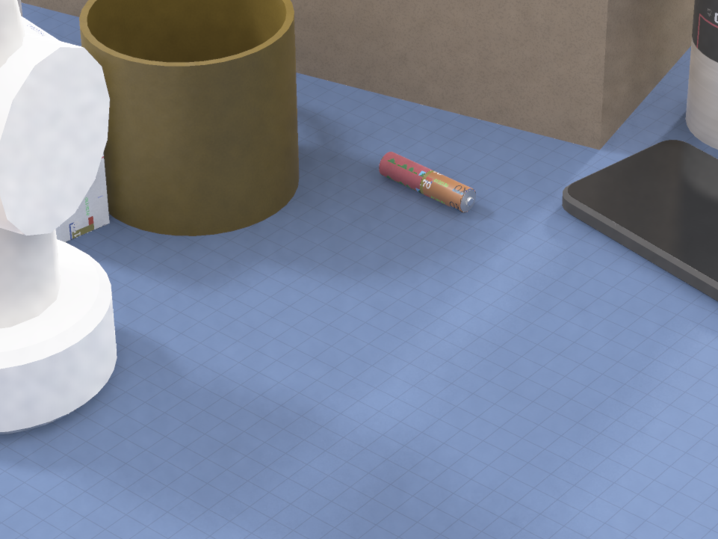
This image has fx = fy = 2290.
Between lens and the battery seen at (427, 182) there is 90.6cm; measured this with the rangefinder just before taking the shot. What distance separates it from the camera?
90.6cm
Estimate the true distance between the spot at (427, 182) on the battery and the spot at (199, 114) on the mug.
around 10.1cm
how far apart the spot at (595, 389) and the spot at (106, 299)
around 17.4cm
